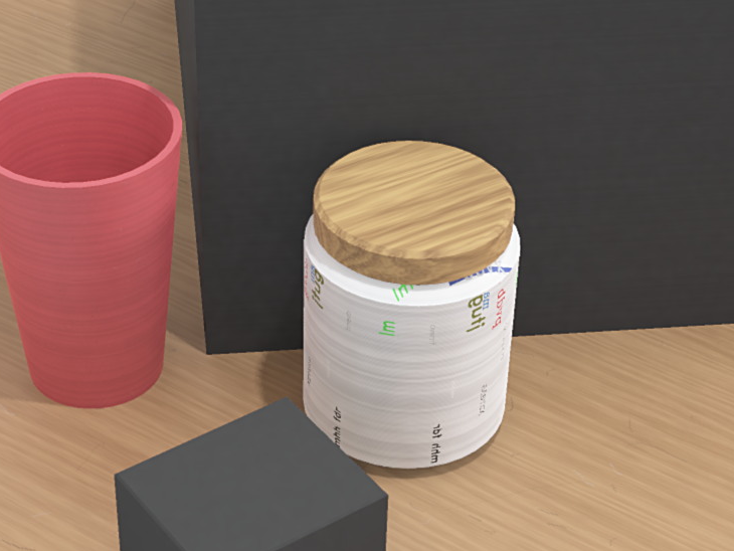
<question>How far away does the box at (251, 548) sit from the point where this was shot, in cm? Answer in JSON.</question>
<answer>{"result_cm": 59}</answer>
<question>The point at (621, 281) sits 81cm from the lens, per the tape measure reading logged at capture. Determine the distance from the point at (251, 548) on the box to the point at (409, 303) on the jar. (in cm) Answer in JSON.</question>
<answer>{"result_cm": 12}</answer>
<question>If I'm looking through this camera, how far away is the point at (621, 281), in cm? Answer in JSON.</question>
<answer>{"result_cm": 81}</answer>
